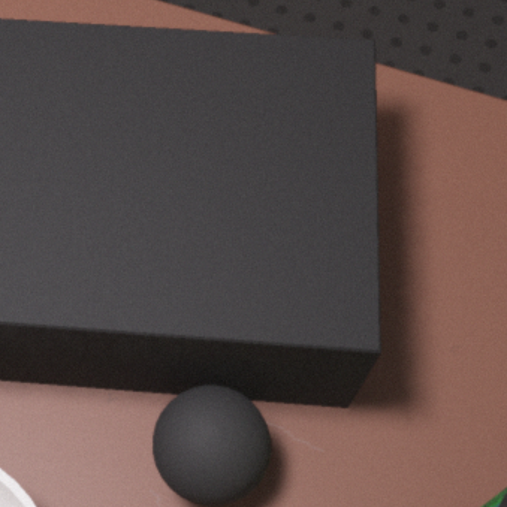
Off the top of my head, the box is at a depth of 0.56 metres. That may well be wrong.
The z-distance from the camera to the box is 0.409 metres.
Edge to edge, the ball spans 0.041 metres.
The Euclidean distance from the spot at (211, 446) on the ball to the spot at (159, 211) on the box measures 0.083 metres.
